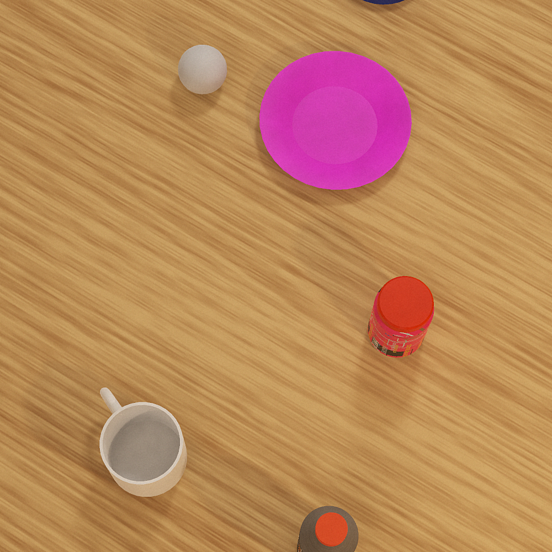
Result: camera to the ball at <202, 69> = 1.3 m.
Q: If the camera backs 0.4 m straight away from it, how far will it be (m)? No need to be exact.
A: 1.7
